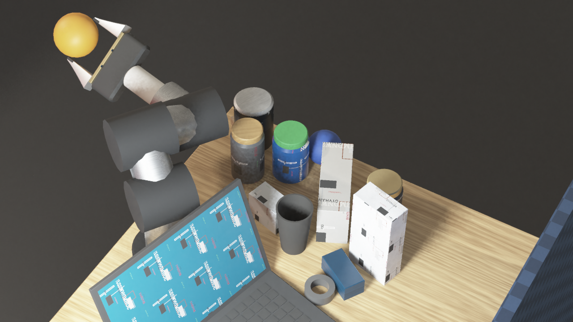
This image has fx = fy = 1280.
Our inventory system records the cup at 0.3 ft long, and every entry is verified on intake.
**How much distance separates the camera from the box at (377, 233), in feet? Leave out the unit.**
5.8

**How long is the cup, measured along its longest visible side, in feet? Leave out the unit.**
0.3

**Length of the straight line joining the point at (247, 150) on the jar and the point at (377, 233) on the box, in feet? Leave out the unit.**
0.8

